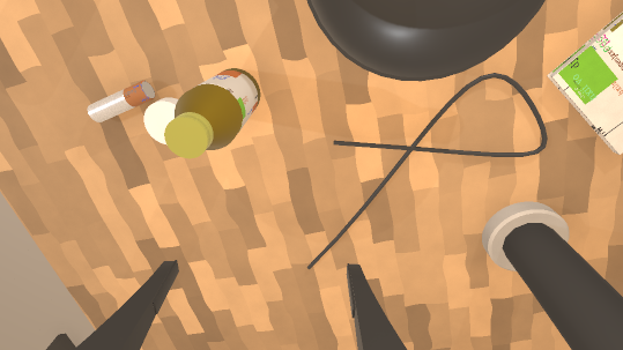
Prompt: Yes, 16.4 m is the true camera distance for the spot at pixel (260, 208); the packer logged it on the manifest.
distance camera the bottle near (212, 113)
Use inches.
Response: Approximately 9.5in

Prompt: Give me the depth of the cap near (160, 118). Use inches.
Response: Approximately 13.8in

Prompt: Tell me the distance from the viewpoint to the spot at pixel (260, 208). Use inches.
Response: It looks closer to 16.4in, so I'd double-check that 16.4 m.

